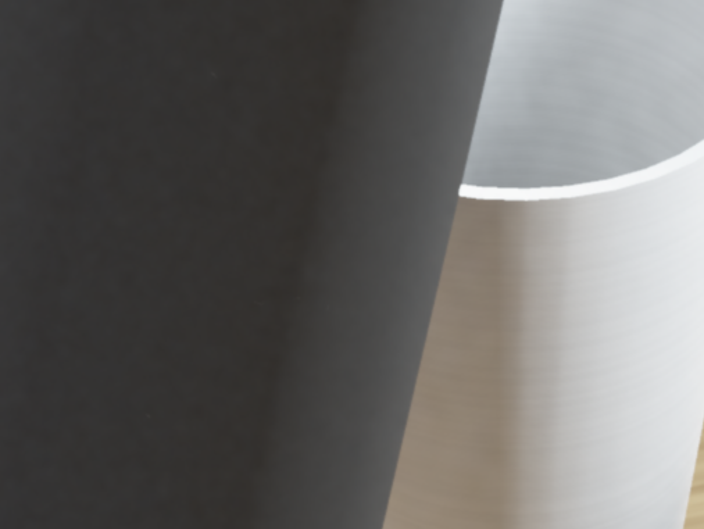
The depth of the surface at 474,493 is 33 in.
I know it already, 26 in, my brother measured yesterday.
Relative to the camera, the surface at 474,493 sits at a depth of 26 in.
